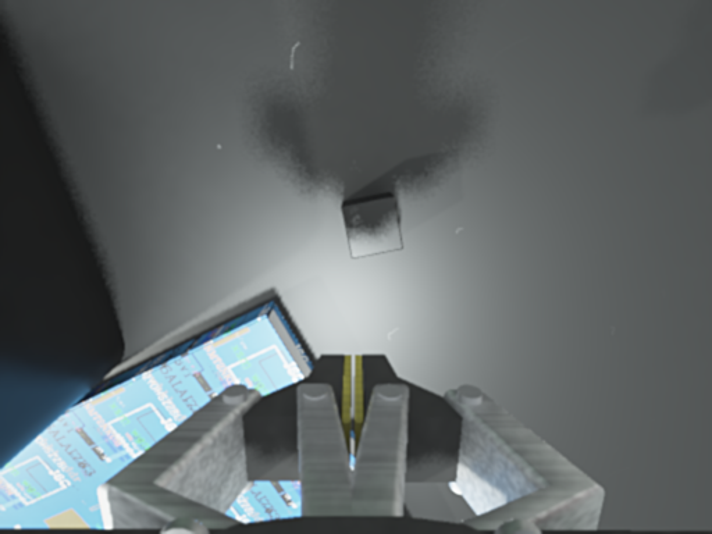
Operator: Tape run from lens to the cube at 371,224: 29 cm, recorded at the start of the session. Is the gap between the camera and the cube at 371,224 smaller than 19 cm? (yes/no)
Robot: No
